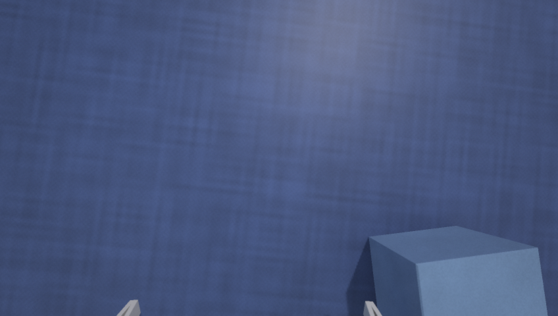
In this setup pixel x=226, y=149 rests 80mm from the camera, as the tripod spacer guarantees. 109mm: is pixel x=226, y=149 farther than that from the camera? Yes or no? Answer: no
